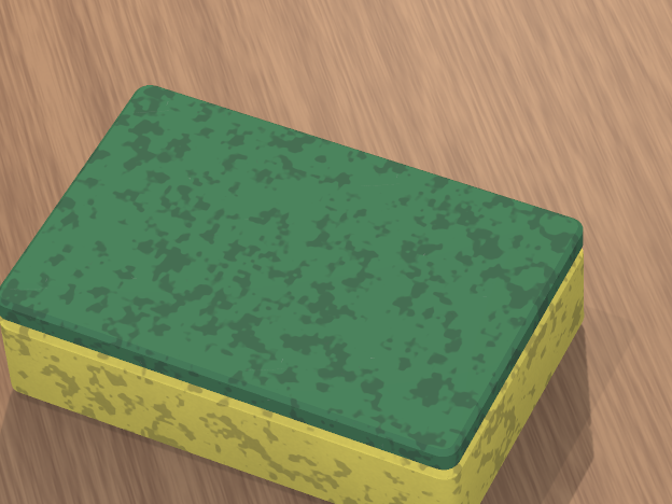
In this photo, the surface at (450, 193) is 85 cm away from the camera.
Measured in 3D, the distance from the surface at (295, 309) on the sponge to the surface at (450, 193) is 5 cm.
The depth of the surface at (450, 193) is 85 cm.
